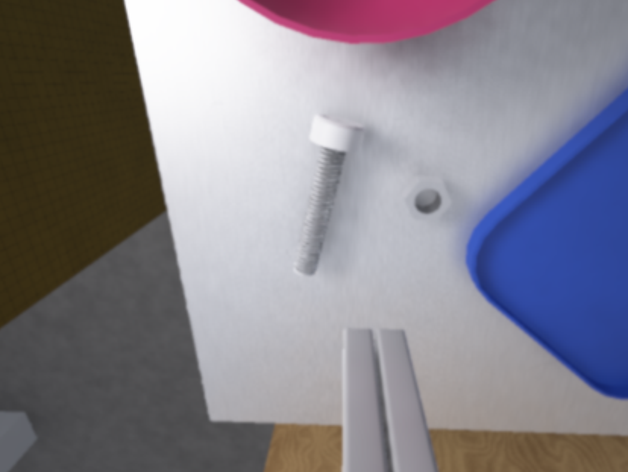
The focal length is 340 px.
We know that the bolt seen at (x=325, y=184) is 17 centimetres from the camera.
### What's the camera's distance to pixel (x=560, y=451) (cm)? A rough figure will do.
49 centimetres

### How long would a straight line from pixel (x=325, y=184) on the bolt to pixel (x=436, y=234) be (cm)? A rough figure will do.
8 centimetres

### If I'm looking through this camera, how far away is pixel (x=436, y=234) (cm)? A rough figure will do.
19 centimetres

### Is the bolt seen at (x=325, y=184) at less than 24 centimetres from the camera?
Yep

